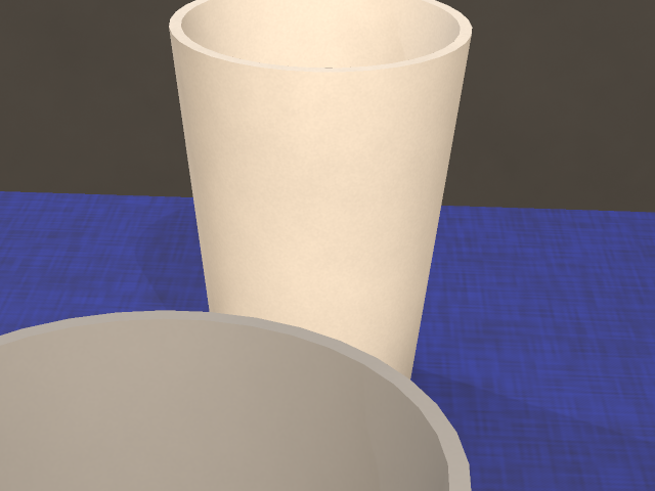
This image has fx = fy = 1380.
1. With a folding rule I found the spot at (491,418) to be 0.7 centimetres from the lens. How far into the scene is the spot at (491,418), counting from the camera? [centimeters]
0.7 centimetres can't be right. It looks like about 38.6 centimetres.
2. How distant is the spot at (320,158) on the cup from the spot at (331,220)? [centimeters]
1.8 centimetres
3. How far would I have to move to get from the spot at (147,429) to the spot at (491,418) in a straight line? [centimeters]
16.8 centimetres
